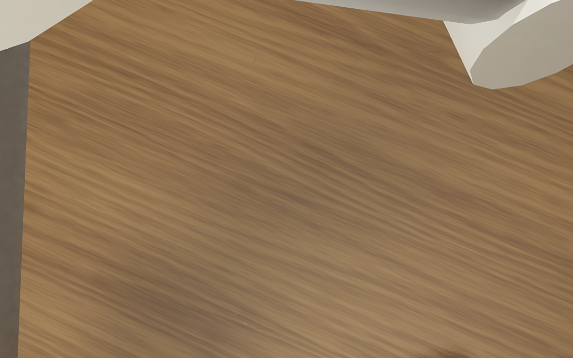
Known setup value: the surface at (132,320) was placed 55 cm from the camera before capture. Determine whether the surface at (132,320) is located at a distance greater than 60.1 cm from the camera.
No.

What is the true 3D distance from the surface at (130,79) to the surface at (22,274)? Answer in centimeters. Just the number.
10.8

